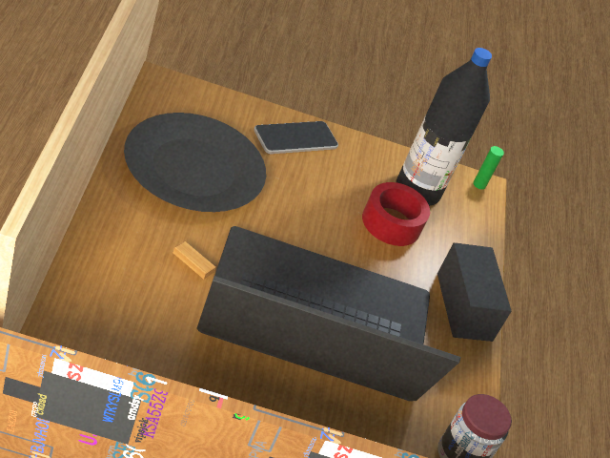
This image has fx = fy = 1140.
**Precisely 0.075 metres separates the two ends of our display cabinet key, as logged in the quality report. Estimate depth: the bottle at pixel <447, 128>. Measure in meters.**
1.9 metres.

